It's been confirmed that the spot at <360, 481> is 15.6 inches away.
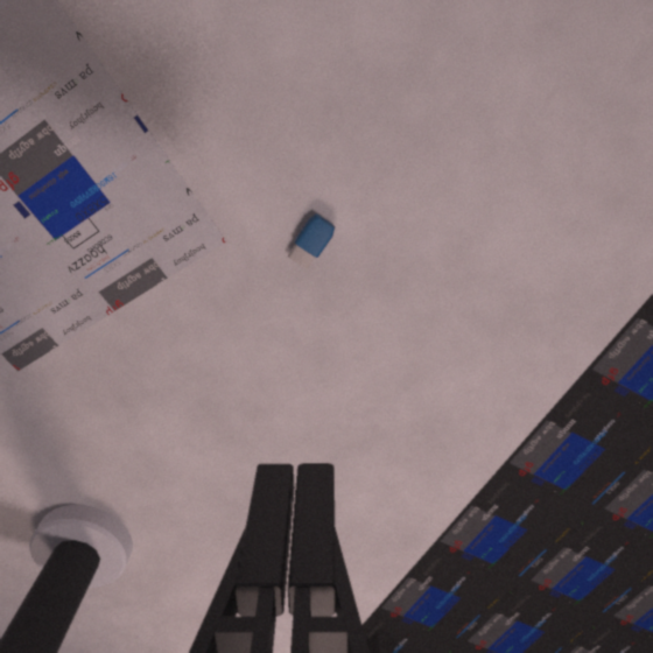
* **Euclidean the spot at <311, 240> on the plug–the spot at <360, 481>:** 7.7 inches.
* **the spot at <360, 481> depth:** 15.6 inches.
